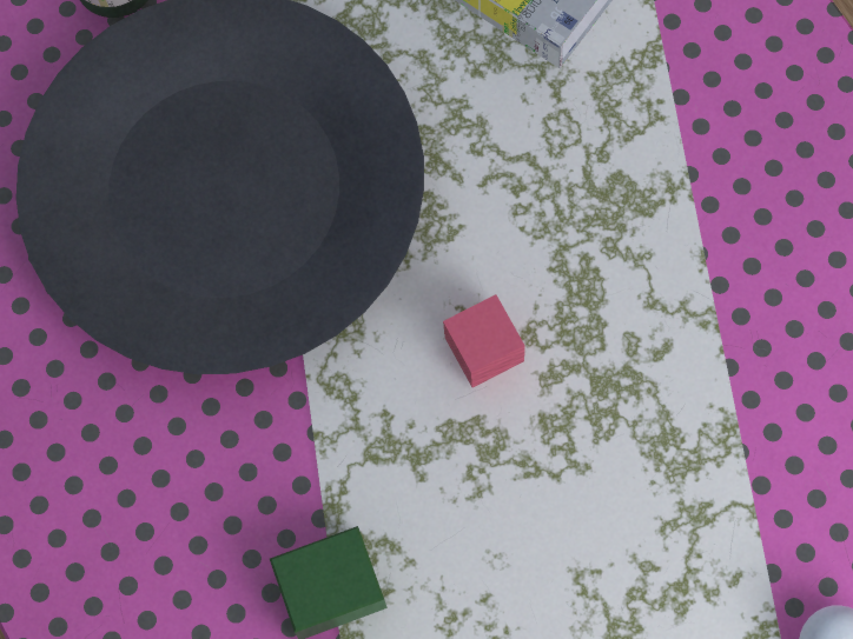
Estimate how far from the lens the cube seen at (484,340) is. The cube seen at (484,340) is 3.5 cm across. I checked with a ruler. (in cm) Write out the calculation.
True size = 3.5 cm, as given
Edges: (454, 356), (513, 326)
Size in pixels = sqrt((513 - 454)**2 + (356 - 326)**2) = 66 px
Focal length ~ 2170 px
Depth = focal length * true size / size in pixels = 2170 * 3.5 / 66 = 115.1 cm
